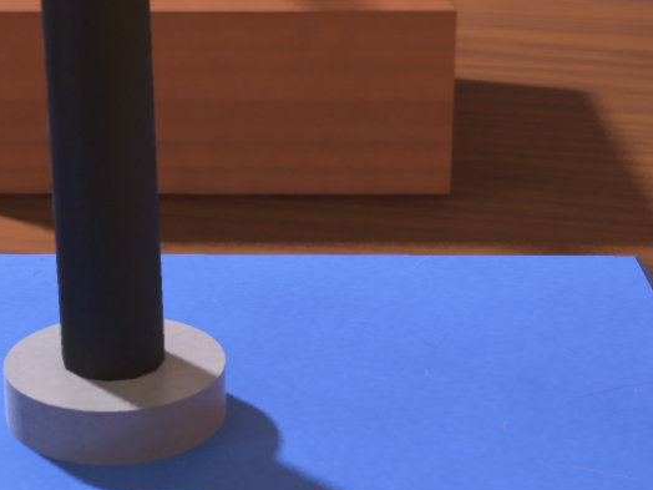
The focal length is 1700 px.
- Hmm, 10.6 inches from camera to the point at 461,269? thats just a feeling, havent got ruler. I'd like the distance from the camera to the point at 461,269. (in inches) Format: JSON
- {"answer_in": 7.2}
